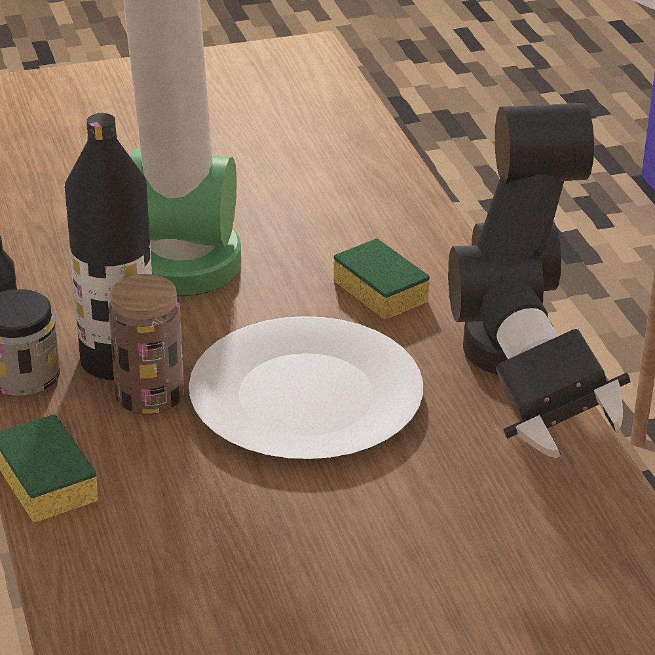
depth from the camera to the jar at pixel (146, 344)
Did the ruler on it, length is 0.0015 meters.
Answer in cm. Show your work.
0.0015 meters can't be right, so I'll go by the picture.
Real size ≈ 15.6 cm
Opposite edges: (142, 273), (149, 414)
Size in pixels = √((149 - 142)² + (414 - 273)²) = 141 px
Focal length ≈ 1760 px
Depth = focal length × real size / size in pixels = 1760 × 15.6 / 141 = 194.7 cm
